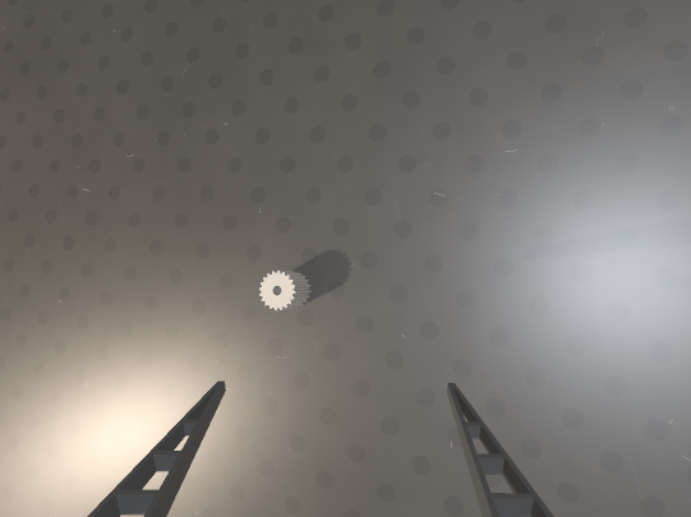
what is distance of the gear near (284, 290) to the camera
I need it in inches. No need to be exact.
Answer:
10 inches
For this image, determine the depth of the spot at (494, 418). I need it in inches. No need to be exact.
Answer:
9 inches
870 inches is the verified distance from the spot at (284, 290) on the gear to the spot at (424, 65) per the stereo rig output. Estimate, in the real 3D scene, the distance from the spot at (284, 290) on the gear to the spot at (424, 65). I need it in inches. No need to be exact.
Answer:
870 inches can't be right. It looks like about 6 inches.
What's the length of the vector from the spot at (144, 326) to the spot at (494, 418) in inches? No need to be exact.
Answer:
9 inches
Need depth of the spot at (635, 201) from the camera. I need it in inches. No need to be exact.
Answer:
9 inches
